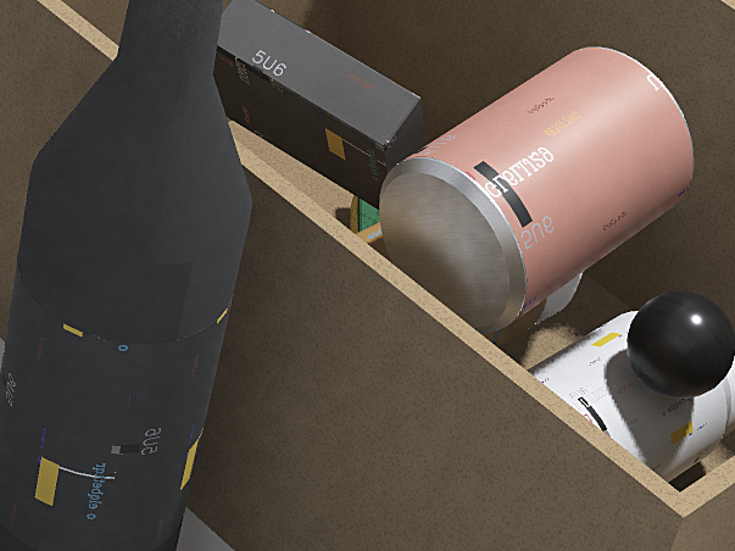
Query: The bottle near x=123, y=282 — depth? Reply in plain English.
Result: Depth: 826 mm.
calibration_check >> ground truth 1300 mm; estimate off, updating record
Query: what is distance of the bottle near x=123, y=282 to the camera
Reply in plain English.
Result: That's given as 1300 mm.
